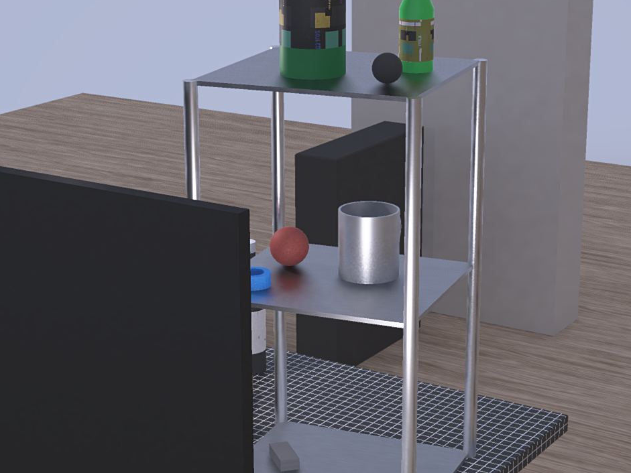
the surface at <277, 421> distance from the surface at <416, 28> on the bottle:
0.7 meters.
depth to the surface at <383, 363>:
4.6 meters.
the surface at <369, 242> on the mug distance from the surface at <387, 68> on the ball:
0.3 meters.
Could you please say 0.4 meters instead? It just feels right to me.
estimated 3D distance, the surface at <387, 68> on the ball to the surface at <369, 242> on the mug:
0.3 meters.
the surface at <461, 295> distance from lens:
5 meters.
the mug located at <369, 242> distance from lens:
2.1 meters.
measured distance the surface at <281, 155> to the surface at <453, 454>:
0.5 meters.
